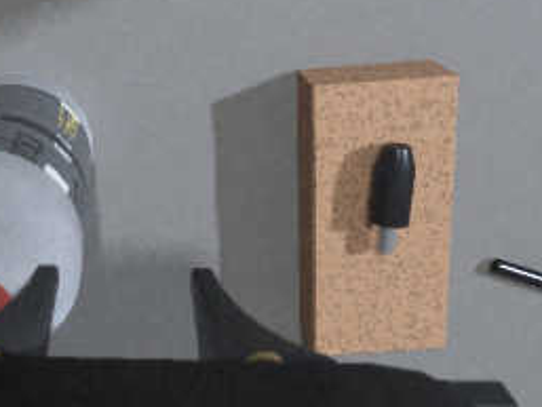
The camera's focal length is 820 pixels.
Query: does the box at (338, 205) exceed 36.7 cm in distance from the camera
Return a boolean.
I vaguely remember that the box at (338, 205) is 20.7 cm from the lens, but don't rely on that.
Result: false
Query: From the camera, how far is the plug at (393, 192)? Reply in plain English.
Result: The distance from the camera to the plug at (393, 192) is 26.7 cm.
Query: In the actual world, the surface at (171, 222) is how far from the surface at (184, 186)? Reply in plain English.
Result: The straight-line distance between the surface at (171, 222) and the surface at (184, 186) is 1.5 cm.
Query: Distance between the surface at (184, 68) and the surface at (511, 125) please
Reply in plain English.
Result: A straight line from the surface at (184, 68) to the surface at (511, 125) would be 11.7 cm long.
